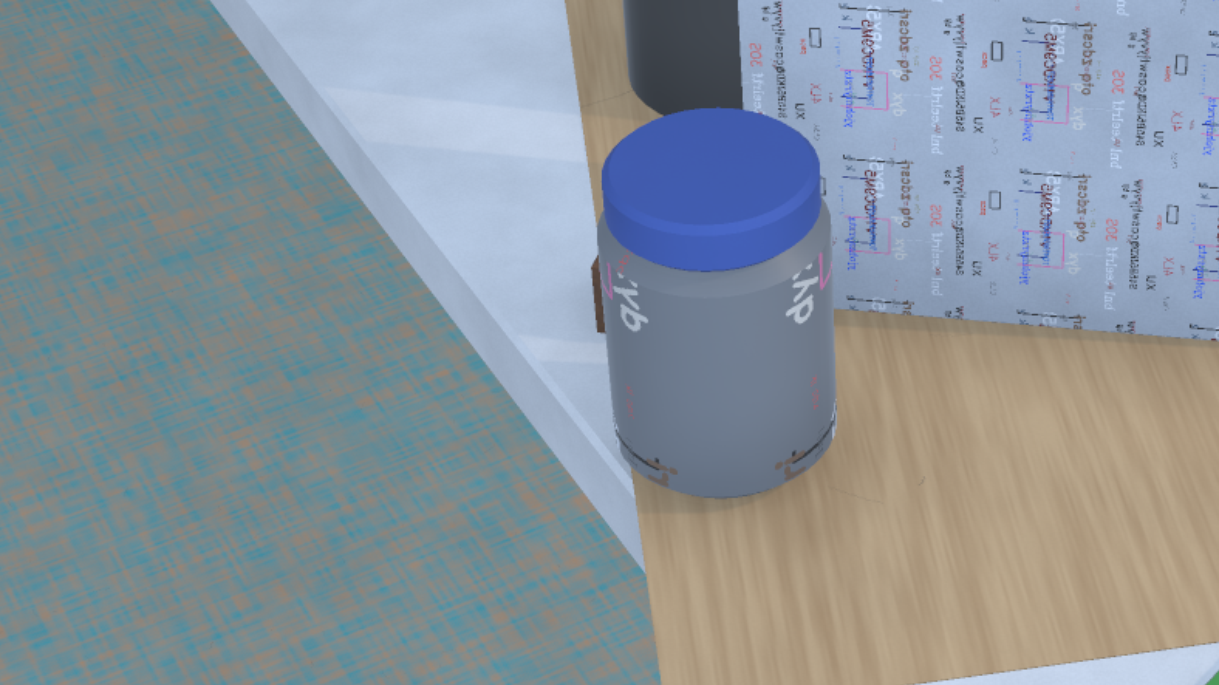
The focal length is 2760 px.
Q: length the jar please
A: roughly 10.5 cm
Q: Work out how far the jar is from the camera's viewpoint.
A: roughly 71.1 cm
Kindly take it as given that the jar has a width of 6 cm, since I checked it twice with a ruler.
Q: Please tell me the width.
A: 6 cm
